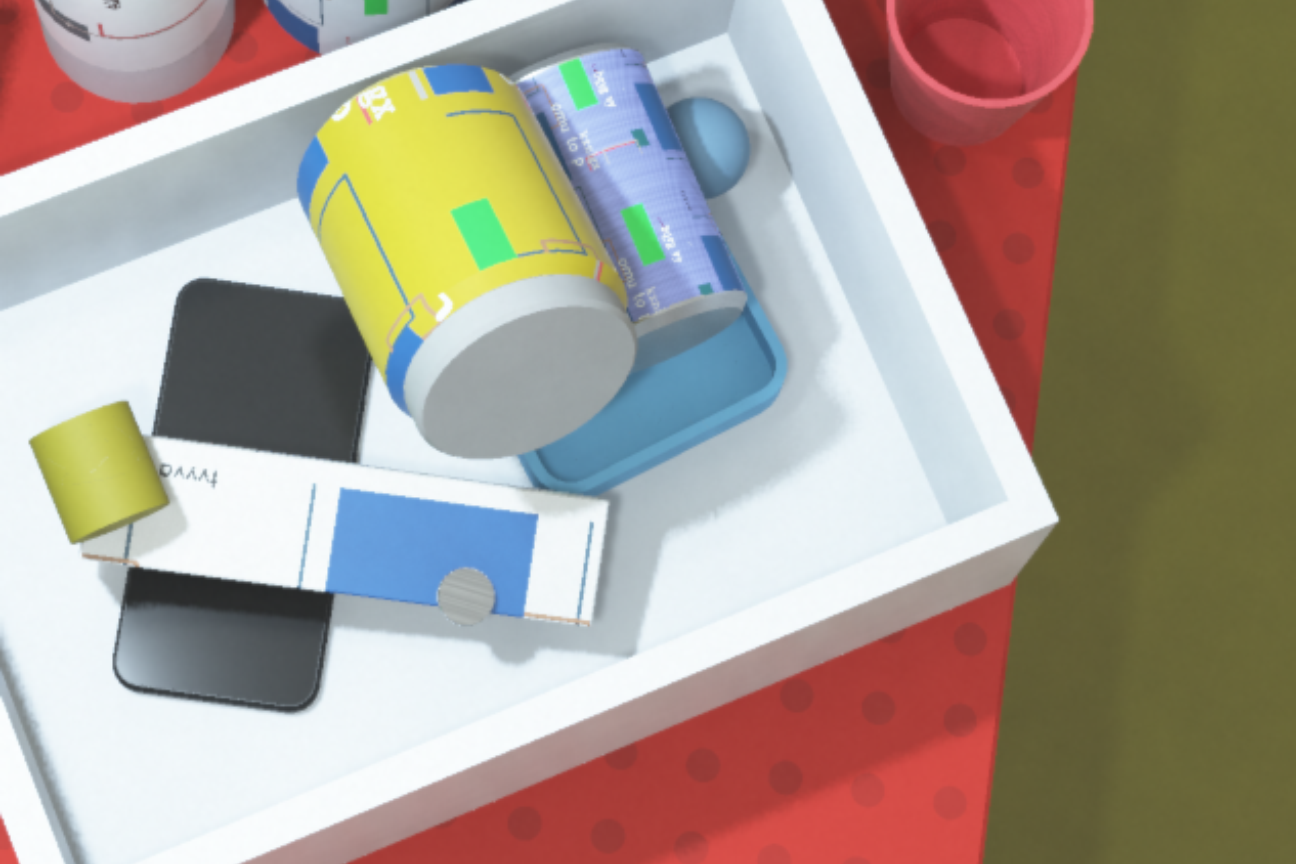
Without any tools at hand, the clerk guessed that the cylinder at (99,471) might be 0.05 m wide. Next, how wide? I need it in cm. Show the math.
Distance from the camera ≈ 140.7 cm
Endpoints: (50, 491), (149, 451)
Size in the image = √((149 − 50)² + (491 − 451)²) = 107 px
Focal length ≈ 3970 px
Actual size = distance from the camera × size in the image ÷ focal length = 140.7 × 107 ÷ 3970 = 3.8 cm
